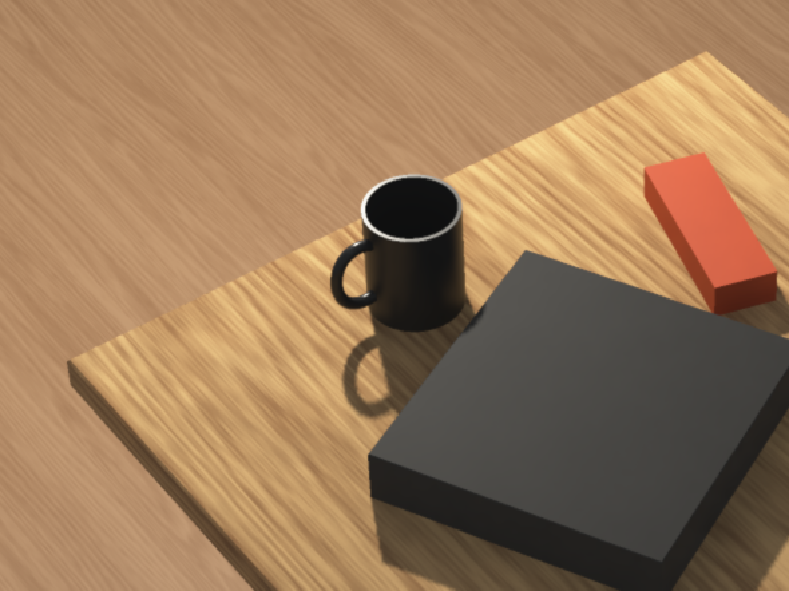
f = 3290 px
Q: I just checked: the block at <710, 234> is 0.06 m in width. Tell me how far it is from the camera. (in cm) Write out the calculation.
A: Actual span = 6.0 cm, as given
Opposite edges: (676, 252), (741, 215)
Apparent span = sqrt((741 - 676)^2 + (252 - 215)^2) = 75 px
Distance from the camera = focal length * actual span / apparent span = 3290 * 6.0 / 75 = 263.2 cm
